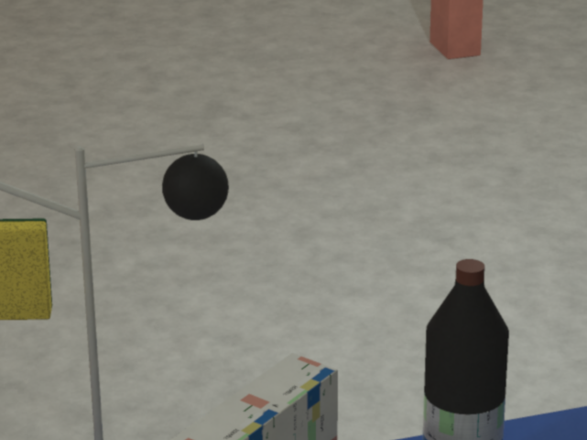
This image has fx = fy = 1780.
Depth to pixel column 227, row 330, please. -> 3.56 meters
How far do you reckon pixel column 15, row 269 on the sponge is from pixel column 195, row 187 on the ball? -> 0.22 meters
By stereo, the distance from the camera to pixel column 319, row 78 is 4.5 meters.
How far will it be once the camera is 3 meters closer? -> 1.5 meters
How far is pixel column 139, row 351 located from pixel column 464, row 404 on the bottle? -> 1.59 meters
